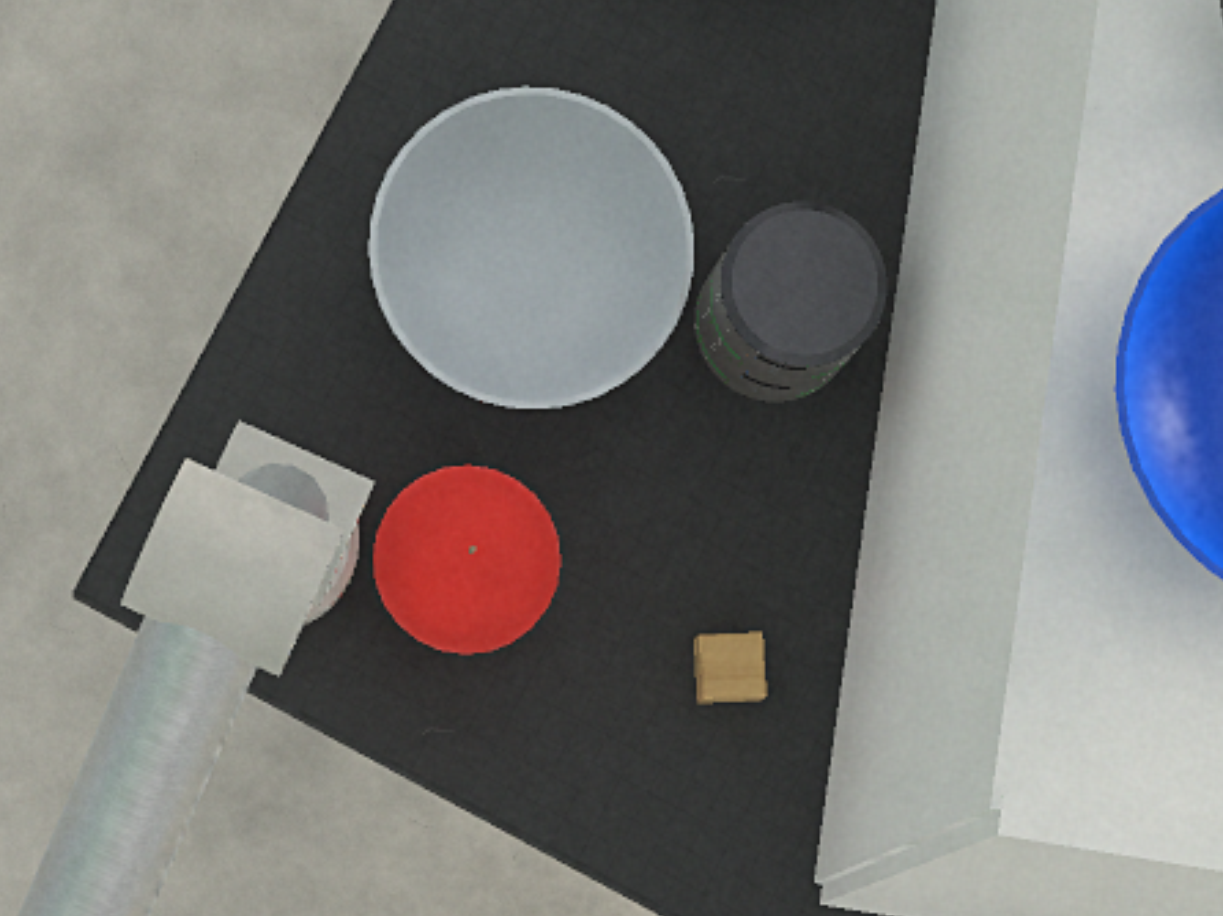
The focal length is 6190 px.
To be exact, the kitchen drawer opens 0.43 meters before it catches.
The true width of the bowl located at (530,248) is 0.13 meters.
